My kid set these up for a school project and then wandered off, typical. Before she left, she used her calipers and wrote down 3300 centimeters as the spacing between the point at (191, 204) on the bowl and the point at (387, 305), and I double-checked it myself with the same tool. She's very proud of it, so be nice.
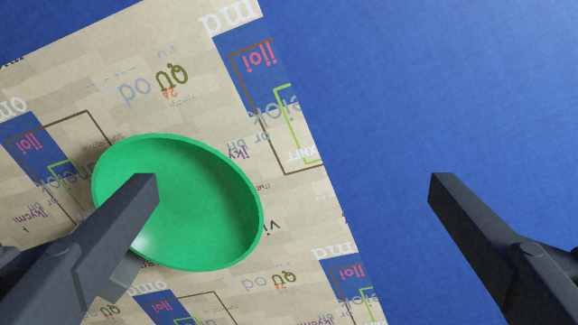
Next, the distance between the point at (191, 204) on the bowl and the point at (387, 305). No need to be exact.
That 3300 centimeters doesn't fit this picture. I'd estimate 18 centimeters.
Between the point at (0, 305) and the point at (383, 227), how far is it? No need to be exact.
Somewhere around 23 centimeters.
